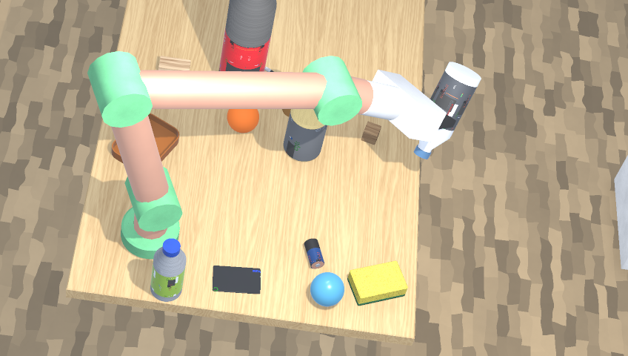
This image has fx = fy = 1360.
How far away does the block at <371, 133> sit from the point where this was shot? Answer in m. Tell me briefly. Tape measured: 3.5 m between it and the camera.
The depth is 3.5 m.
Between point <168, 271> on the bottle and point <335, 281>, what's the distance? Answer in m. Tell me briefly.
Straight line: 0.4 m.
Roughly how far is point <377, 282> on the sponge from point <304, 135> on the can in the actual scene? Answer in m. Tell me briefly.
It comes to 0.42 m.
